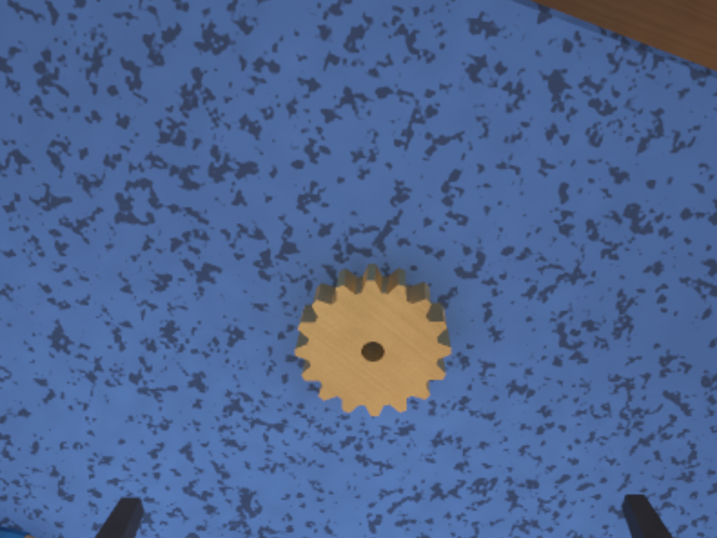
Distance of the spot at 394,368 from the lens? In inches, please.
around 8.7 in
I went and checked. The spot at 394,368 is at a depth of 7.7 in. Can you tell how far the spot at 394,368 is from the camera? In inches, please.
7.7 in
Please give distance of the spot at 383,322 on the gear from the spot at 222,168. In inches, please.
around 2.5 in
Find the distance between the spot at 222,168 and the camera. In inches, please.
around 7.4 in
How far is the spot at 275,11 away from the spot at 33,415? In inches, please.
around 6.2 in
